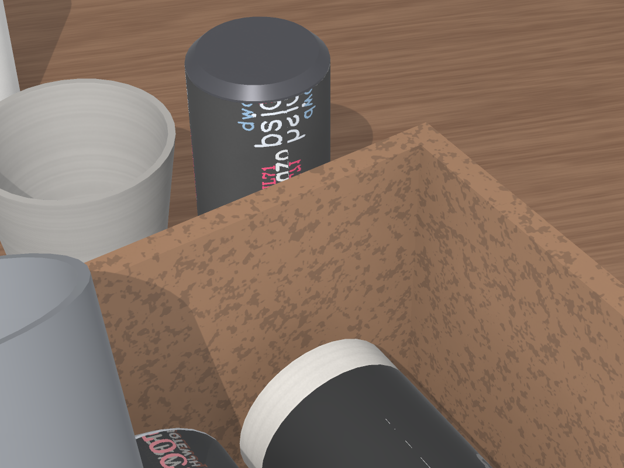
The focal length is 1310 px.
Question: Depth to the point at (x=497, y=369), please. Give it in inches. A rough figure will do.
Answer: roughly 18 inches

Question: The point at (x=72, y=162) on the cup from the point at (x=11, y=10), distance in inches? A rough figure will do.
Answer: roughly 9 inches

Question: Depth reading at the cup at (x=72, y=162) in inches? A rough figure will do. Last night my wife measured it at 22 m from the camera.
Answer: About 22 inches, going by the photo. Is 22 m a typo?

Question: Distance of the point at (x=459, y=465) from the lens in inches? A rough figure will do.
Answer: roughly 16 inches

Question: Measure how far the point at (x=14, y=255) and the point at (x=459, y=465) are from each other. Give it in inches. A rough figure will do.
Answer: roughly 6 inches

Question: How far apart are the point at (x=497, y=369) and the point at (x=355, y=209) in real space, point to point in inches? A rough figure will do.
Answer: roughly 3 inches

